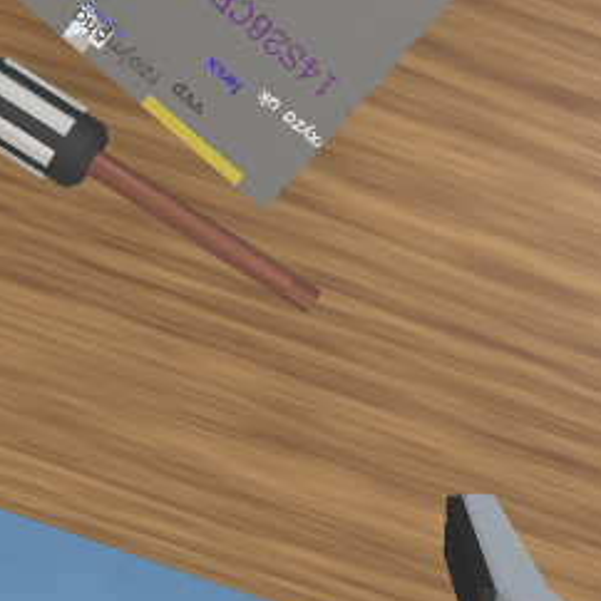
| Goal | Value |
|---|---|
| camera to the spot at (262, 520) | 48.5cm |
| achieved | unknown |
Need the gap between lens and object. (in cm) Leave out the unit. 35.9
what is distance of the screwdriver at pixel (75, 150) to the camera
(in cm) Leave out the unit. 30.1
